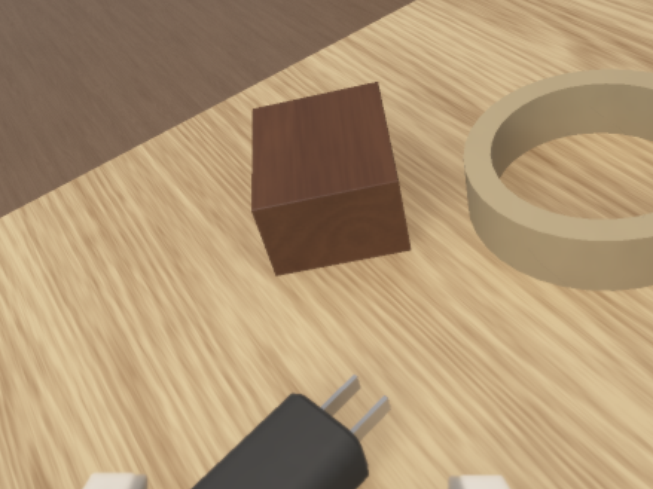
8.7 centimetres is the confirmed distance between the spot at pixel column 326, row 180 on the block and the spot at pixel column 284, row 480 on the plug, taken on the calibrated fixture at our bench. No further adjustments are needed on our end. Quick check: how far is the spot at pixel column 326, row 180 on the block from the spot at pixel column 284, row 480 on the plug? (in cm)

8.7 centimetres

